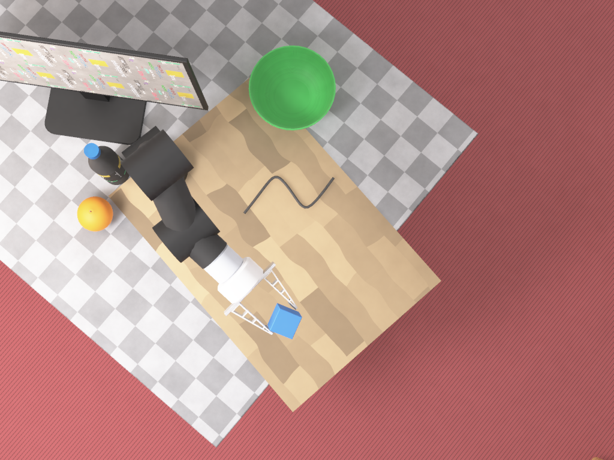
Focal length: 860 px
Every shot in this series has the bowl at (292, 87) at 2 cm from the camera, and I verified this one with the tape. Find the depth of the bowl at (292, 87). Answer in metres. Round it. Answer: I think there's been a mix-up: it looks like 2 m, not 2 cm.
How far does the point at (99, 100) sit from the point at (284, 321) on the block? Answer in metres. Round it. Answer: 0.7 m.
